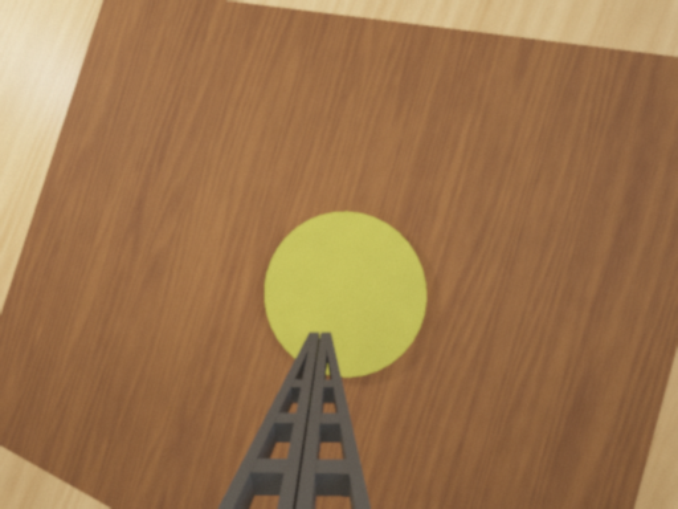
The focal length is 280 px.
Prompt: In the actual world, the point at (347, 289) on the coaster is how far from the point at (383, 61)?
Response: Approximately 14 centimeters

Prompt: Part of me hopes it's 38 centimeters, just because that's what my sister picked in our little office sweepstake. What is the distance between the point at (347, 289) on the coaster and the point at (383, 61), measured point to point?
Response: Approximately 14 centimeters

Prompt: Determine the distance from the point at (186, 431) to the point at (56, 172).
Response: Approximately 20.9 centimeters

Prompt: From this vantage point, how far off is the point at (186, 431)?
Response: Approximately 17.3 centimeters

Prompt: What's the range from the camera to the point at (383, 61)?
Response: Approximately 16.9 centimeters

